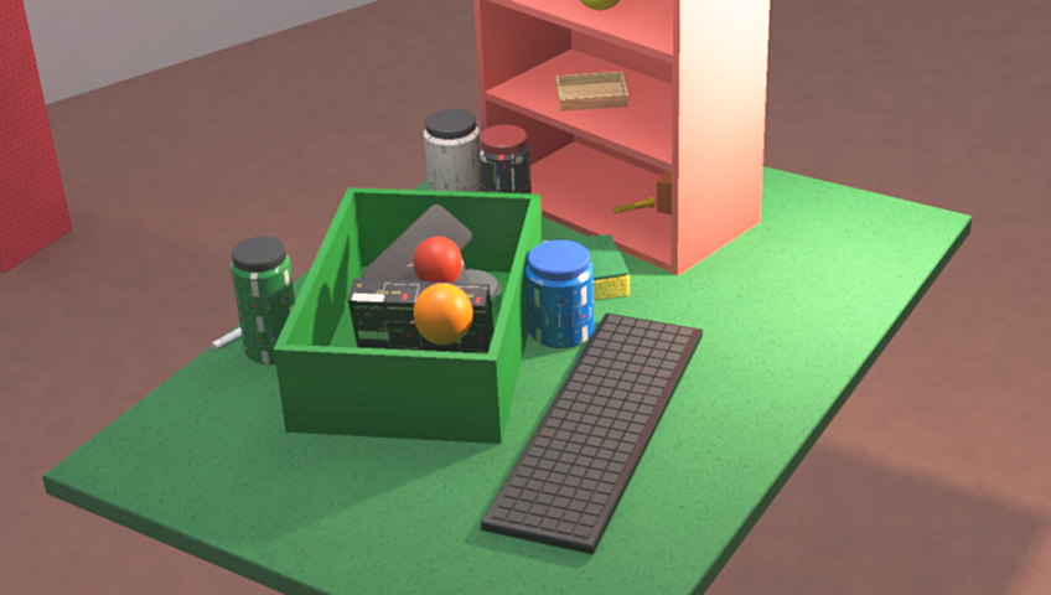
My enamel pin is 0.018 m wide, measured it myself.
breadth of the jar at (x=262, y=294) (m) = 0.07
